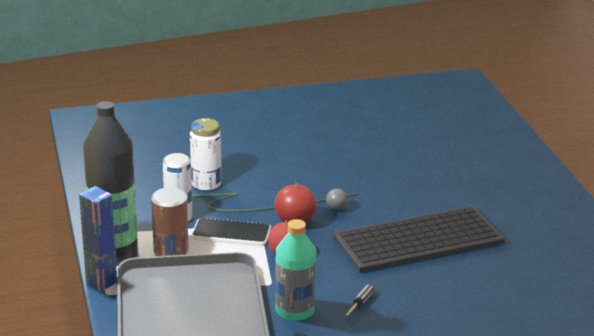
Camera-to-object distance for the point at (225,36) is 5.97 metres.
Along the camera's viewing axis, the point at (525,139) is 3.36 metres out.
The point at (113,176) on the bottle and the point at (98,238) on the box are 0.14 metres apart.
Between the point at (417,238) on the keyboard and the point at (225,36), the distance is 3.22 metres.
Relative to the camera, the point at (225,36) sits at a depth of 5.97 metres.
